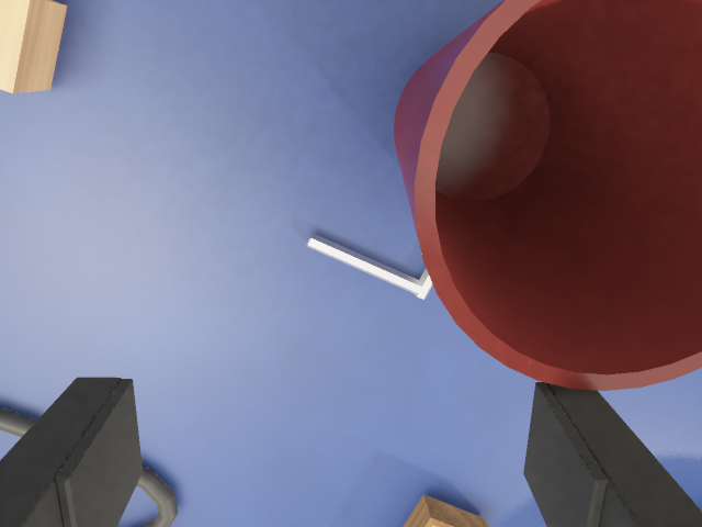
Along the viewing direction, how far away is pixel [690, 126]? 11.9cm.
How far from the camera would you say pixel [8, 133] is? 16.6cm.
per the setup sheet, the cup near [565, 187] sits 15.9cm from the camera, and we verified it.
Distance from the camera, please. 15.9cm.
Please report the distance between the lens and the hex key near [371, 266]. 18.2cm.
